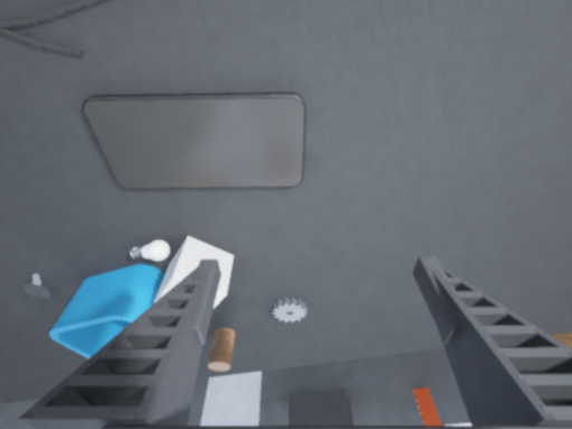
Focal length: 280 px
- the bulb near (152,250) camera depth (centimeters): 25.9
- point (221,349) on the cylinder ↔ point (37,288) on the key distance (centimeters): 22.4
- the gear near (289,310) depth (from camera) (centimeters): 34.2
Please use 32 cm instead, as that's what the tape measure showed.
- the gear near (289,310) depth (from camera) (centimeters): 32
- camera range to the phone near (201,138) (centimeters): 18.5
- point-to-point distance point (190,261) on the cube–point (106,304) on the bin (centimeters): 9
